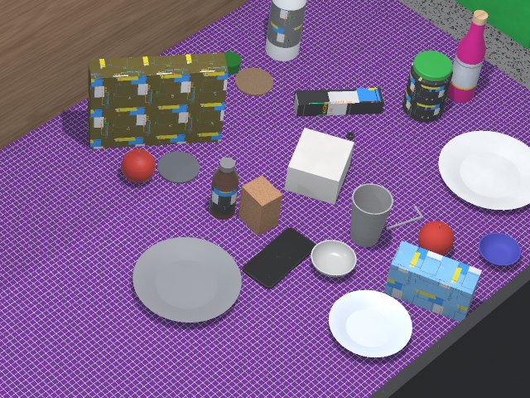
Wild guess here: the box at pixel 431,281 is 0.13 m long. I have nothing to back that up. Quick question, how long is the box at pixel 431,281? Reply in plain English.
Along its longest axis, the box at pixel 431,281 measures 0.17 m.

